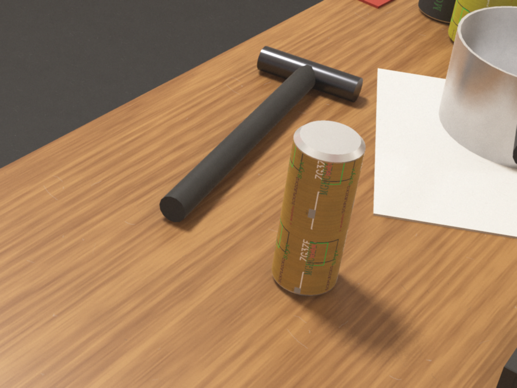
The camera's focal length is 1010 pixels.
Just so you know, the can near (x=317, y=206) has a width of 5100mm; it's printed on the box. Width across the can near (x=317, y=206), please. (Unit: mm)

It looks closer to 52mm, so I'd double-check that 5100mm.

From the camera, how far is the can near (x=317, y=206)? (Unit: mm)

733mm

